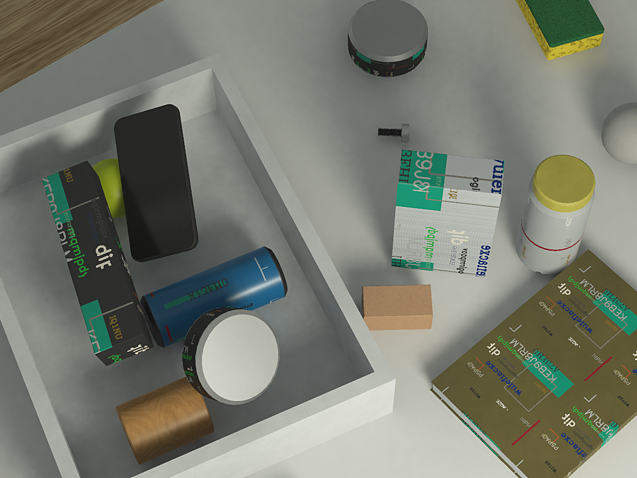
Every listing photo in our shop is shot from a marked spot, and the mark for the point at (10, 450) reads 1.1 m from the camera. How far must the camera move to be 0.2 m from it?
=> 0.9 m.
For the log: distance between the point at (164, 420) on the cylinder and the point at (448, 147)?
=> 0.37 m.
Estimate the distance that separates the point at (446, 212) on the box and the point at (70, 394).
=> 0.34 m.
